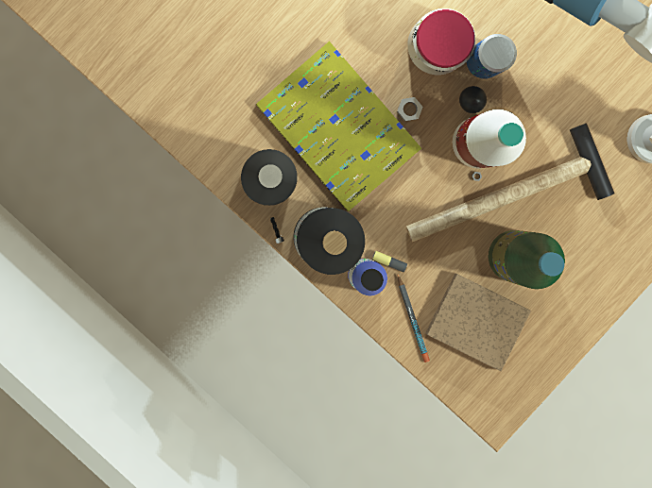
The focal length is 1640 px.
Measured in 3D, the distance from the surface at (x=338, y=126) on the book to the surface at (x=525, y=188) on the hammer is 28cm.
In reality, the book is 14cm wide.
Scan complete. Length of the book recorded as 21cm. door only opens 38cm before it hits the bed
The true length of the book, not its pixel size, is 21cm.
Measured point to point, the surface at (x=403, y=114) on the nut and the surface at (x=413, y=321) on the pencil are 31cm apart.
